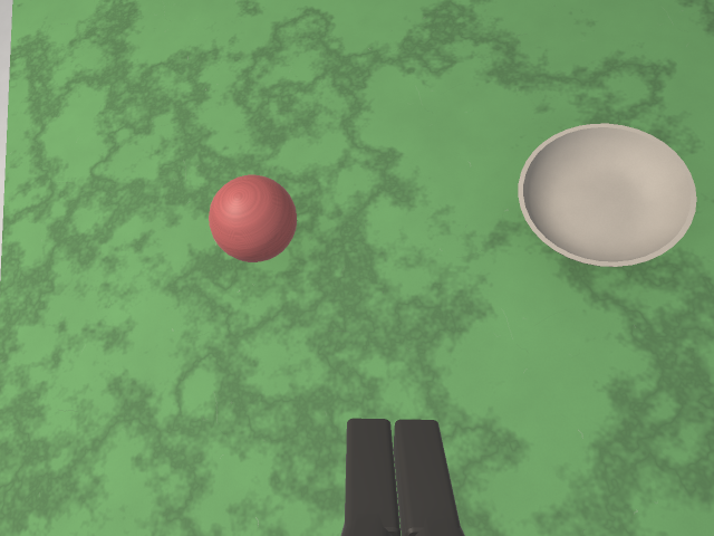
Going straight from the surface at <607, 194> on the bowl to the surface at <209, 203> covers 10.7 inches.
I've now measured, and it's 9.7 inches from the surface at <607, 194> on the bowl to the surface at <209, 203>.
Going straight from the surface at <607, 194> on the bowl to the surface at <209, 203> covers 9.7 inches.
